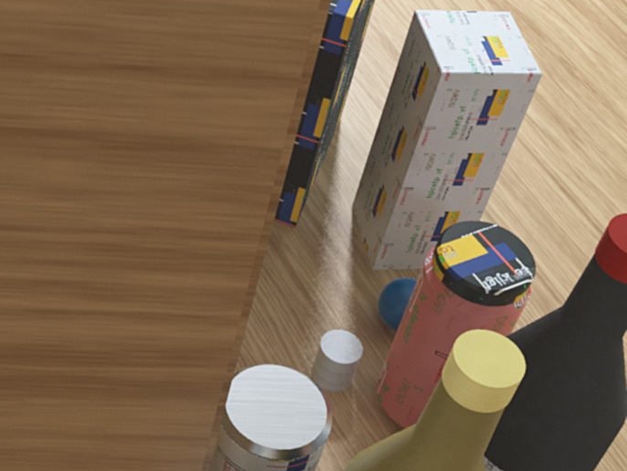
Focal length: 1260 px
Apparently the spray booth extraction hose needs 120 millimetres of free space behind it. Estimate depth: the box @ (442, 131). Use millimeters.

863 millimetres.

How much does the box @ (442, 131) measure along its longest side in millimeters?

205 millimetres.

